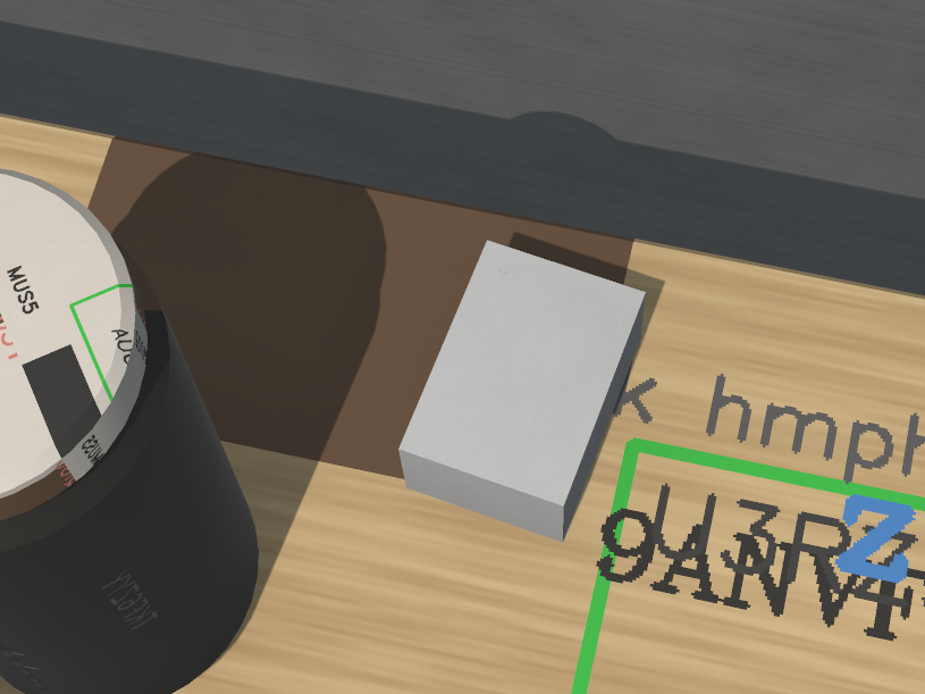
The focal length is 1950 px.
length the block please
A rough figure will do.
6 cm
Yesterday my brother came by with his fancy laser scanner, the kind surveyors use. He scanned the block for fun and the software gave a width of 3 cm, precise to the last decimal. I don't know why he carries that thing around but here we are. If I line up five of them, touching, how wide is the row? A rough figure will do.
15 cm
